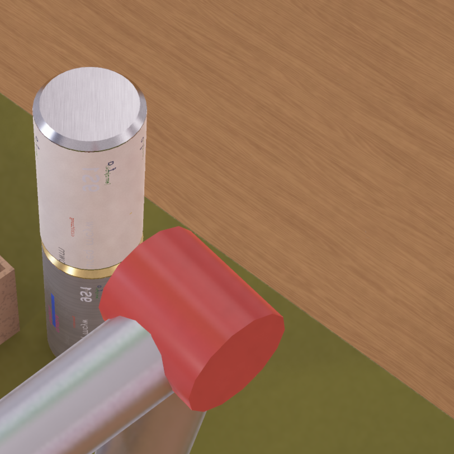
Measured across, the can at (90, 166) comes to 0.064 metres.
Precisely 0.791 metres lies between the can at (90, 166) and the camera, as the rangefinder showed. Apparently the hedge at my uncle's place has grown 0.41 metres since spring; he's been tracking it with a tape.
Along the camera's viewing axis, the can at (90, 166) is 0.791 metres out.
